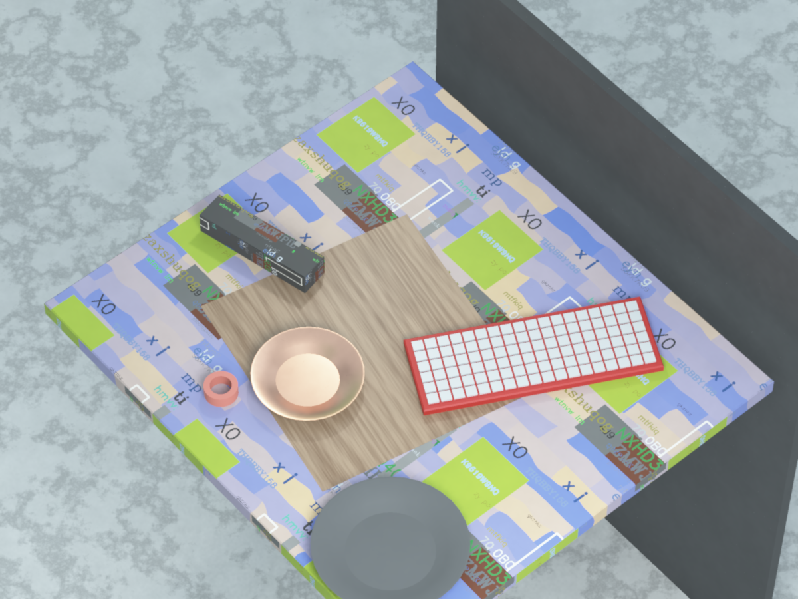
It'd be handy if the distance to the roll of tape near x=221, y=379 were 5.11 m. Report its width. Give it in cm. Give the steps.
Depth ~ 469.4 cm
Endpoints: (204, 390), (237, 387)
Size in the image = sqrt((237 - 204)**2 + (390 - 387)**2) = 33 px
Focal length ~ 3260 px
Actual size = depth * size in the image / focal length = 469.4 * 33 / 3260 = 4.8 cm
